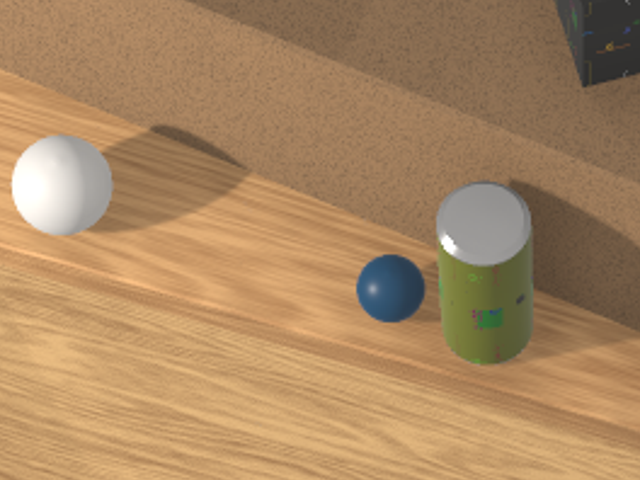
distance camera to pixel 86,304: 3.5 m.
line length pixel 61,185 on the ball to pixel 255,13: 0.2 m.
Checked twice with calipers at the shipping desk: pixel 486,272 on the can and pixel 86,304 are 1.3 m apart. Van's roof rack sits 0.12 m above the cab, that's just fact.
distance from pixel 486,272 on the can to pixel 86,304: 1.3 m.
